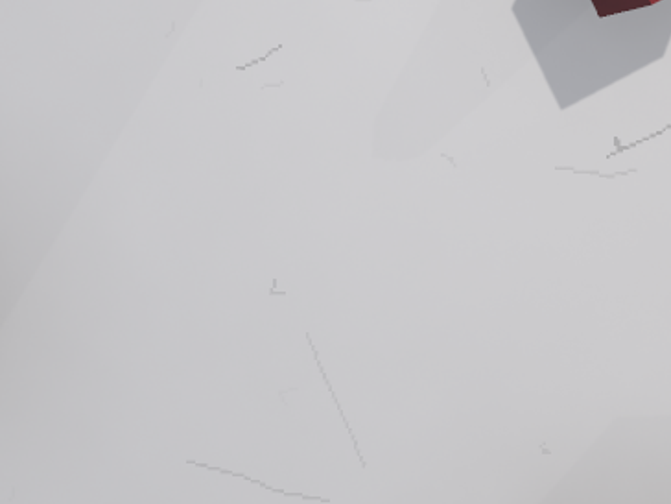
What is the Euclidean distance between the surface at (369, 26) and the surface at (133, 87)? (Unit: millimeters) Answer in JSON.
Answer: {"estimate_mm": 55}
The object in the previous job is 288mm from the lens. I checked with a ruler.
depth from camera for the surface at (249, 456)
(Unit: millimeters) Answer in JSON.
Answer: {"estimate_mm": 218}
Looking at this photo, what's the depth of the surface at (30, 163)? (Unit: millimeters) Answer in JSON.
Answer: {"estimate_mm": 201}
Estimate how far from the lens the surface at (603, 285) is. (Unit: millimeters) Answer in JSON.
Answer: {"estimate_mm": 223}
